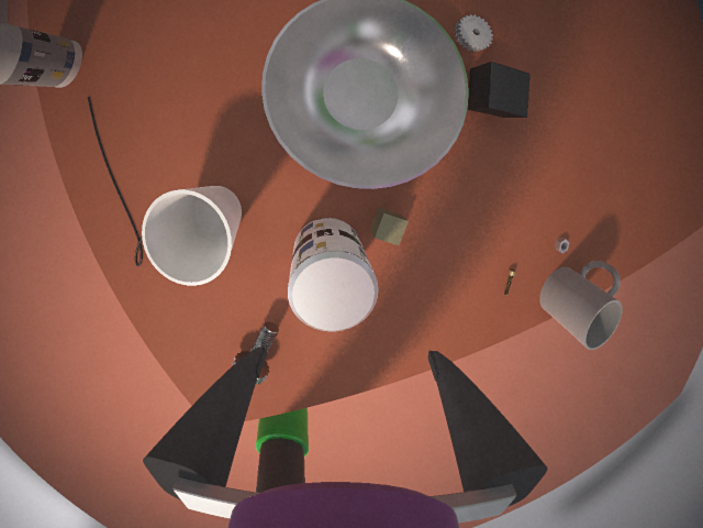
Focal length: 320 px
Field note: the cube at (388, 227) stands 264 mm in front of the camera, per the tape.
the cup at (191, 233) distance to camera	248 mm.
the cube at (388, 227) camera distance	264 mm.
